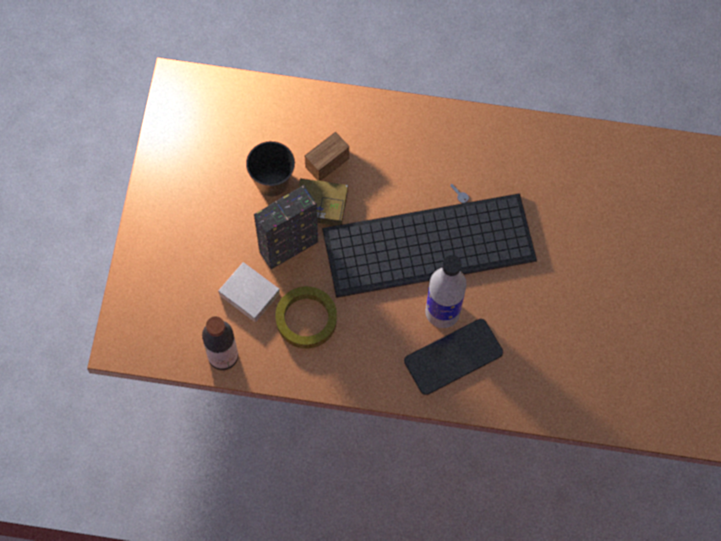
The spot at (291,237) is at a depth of 8 feet.
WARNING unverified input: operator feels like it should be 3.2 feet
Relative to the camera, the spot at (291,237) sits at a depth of 8 feet.
